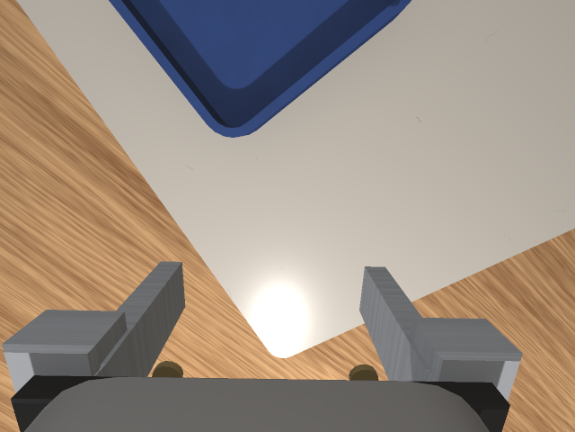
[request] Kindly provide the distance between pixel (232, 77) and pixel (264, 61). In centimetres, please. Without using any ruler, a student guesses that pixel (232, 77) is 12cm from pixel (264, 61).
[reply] Around 2.4cm.
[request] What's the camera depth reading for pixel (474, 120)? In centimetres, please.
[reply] 20cm or so.
